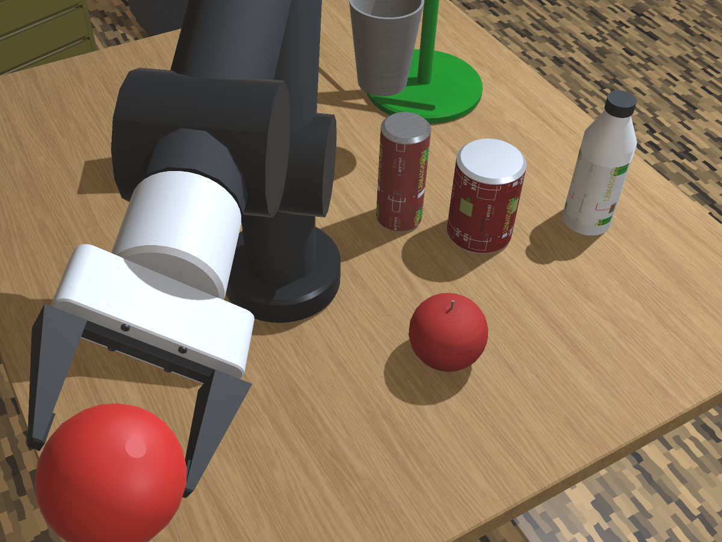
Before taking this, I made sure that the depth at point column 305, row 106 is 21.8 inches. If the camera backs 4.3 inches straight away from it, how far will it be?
26.1 inches.

